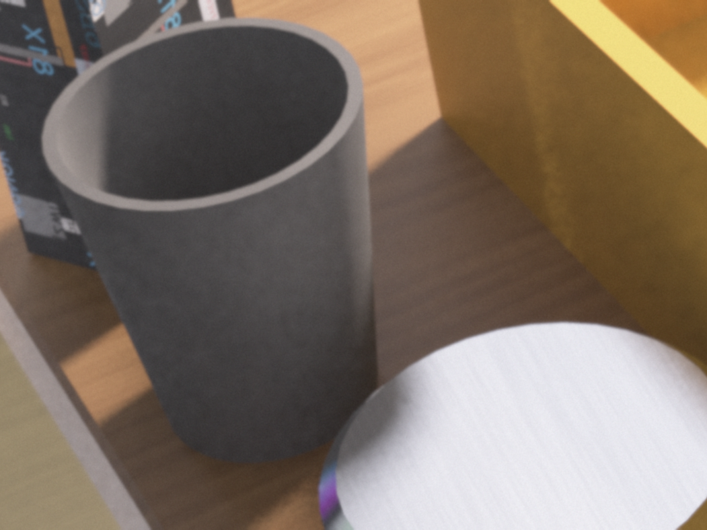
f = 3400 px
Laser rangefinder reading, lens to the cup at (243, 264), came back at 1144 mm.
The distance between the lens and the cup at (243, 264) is 1144 mm.
